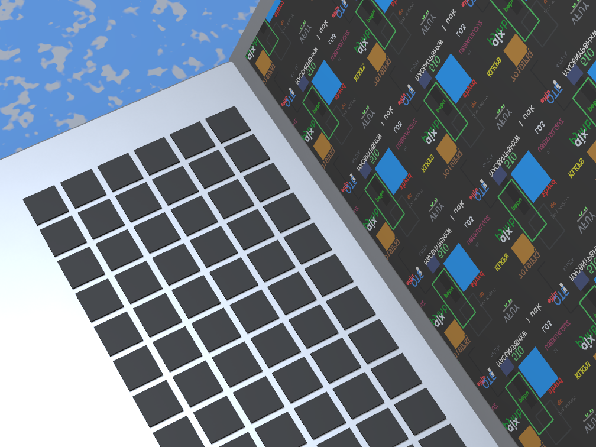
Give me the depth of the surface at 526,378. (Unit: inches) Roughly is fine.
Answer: 22 inches
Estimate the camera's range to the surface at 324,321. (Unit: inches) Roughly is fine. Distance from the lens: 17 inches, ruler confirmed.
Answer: 17 inches
